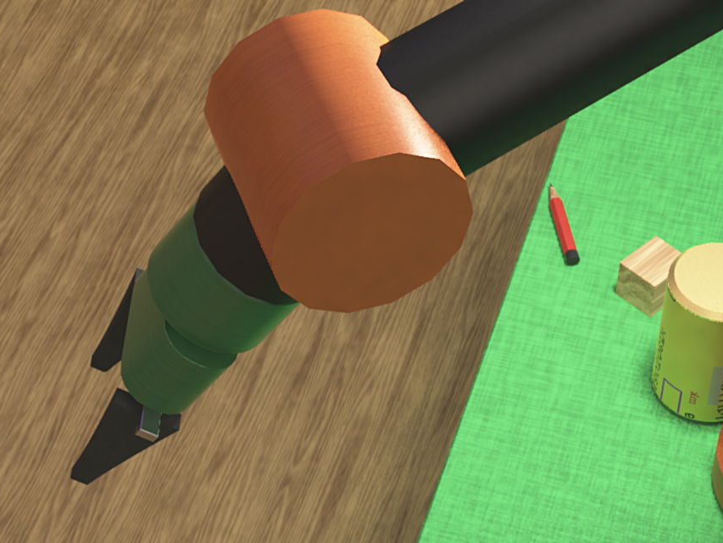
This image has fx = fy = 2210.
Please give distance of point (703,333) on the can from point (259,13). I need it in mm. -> 1605 millimetres
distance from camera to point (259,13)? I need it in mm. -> 2992 millimetres
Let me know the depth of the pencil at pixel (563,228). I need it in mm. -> 1663 millimetres
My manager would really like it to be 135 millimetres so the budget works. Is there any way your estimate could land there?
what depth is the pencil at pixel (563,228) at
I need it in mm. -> 1663 millimetres
